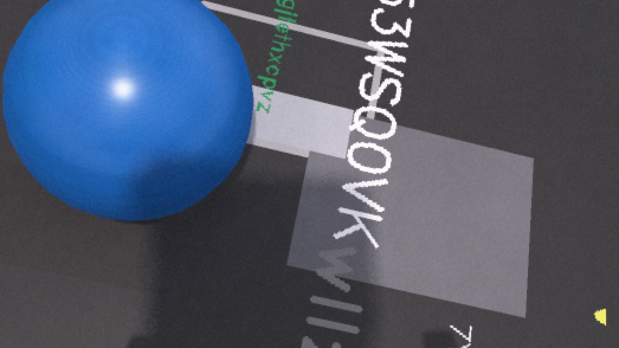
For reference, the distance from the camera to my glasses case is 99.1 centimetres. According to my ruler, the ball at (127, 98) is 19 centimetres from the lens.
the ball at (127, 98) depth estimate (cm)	19
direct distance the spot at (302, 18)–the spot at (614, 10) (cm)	17.1
